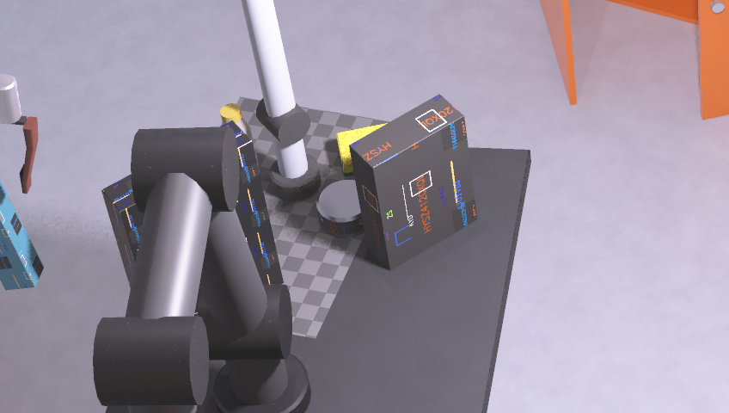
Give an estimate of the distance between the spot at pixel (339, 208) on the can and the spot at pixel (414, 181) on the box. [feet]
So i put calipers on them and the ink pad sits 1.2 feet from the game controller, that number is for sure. 0.6
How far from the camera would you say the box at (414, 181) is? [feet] 10.3
